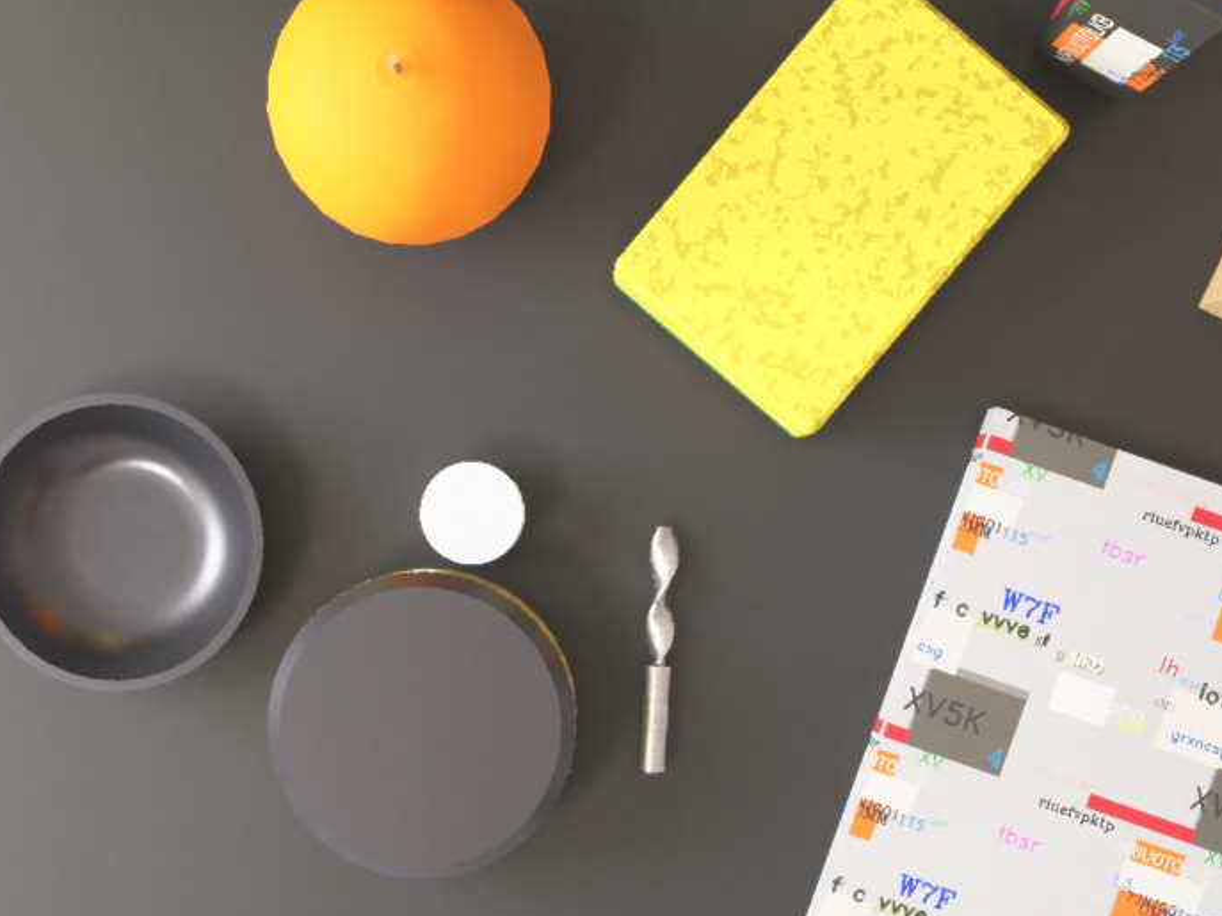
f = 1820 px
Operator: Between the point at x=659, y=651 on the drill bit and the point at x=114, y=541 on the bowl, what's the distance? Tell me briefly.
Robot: I get 0.16 m.
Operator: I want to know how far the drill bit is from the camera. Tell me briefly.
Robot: I'd estimate 0.522 m.
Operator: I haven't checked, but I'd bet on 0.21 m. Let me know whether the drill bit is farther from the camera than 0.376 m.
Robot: yep
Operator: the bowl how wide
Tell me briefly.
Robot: That'd be about 0.082 m.
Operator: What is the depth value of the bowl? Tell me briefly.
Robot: Roughly 0.524 m from the viewpoint.
